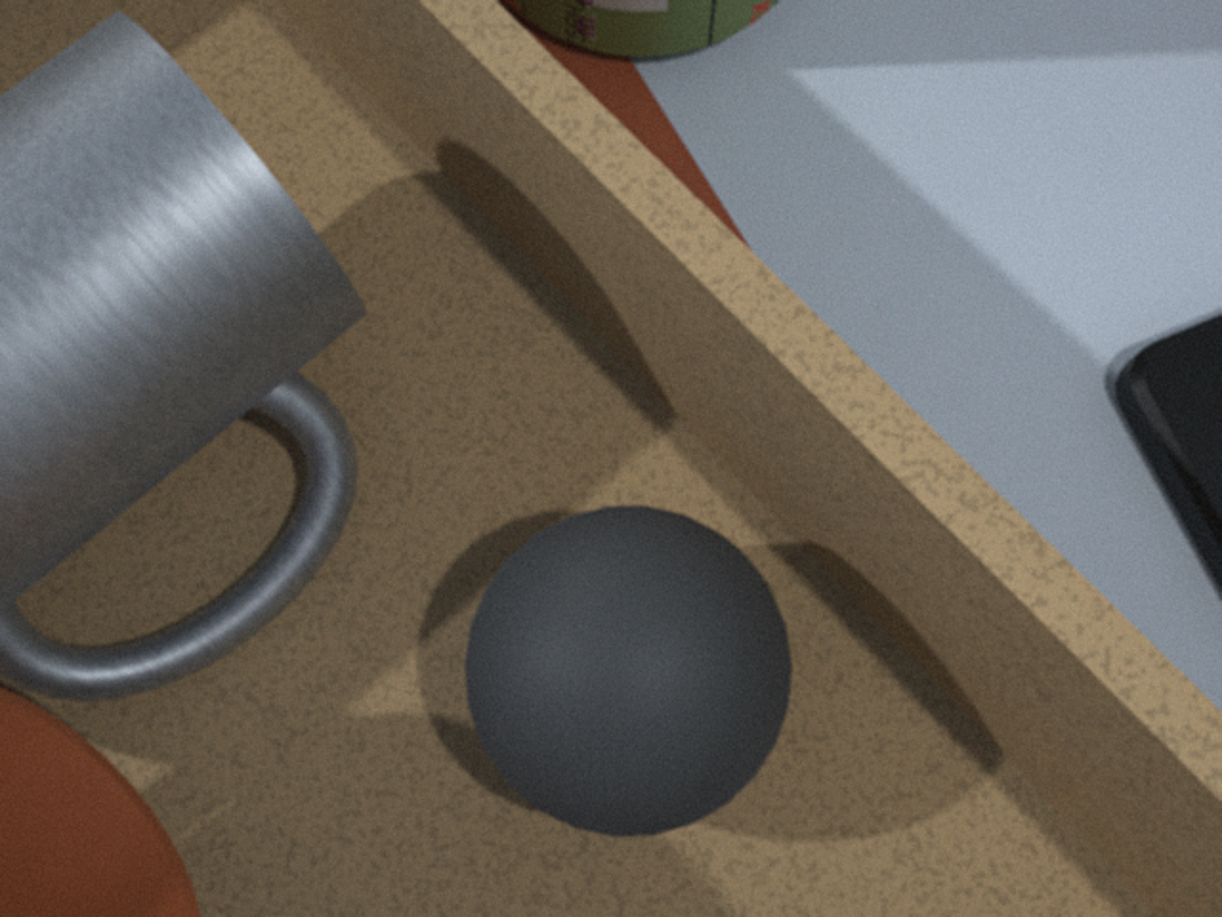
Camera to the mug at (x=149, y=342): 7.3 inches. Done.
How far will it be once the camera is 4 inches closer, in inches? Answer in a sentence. That comes to 3.3 inches.
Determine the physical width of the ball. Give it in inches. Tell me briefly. 2.1 inches
